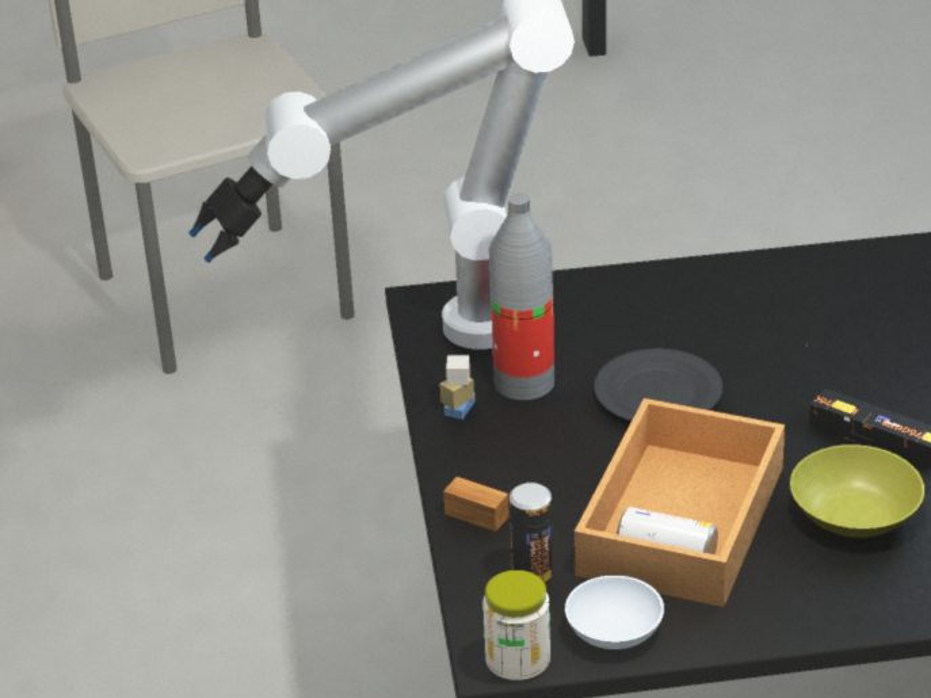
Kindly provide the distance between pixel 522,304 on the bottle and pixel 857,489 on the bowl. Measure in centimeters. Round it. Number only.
53
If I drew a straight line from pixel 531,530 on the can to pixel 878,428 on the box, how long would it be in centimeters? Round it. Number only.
55
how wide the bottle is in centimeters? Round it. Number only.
9
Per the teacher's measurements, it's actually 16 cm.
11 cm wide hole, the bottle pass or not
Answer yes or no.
No.
